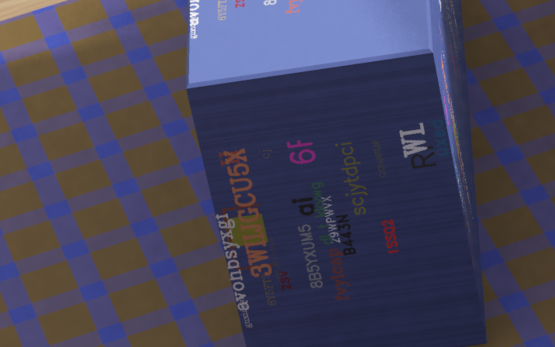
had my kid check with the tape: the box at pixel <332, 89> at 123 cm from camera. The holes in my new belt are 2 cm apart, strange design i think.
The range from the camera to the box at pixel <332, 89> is 123 cm.
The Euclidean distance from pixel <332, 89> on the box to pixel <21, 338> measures 17 cm.
